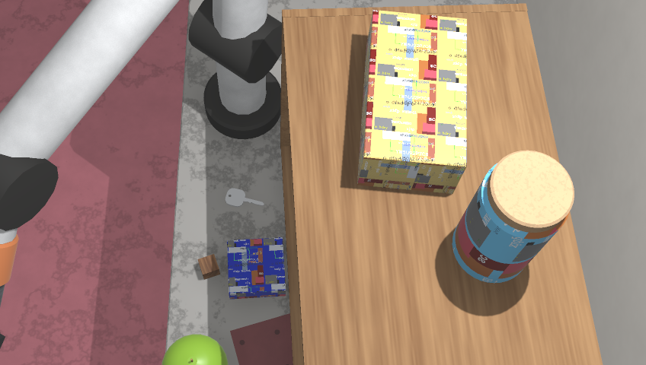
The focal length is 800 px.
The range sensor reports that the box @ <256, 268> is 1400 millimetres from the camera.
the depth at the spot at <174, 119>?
2460 millimetres
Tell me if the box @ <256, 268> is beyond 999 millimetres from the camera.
yes
